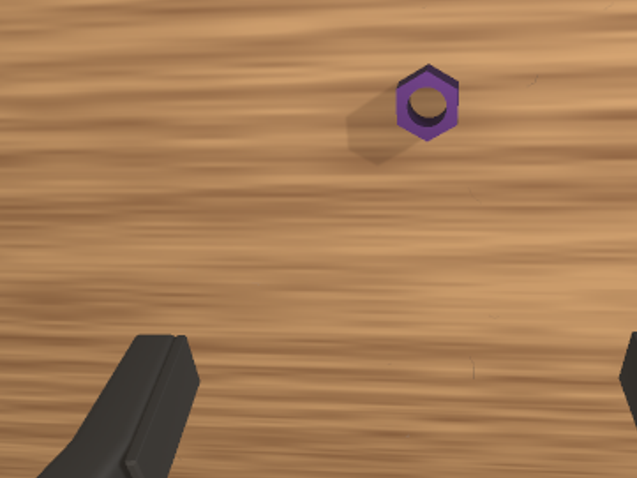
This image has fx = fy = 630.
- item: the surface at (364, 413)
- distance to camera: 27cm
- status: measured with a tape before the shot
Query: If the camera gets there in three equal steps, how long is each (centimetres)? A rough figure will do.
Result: 9cm.
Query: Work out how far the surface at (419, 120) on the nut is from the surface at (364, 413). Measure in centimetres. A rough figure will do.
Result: 13cm.
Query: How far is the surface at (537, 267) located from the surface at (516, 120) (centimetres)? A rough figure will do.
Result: 5cm.
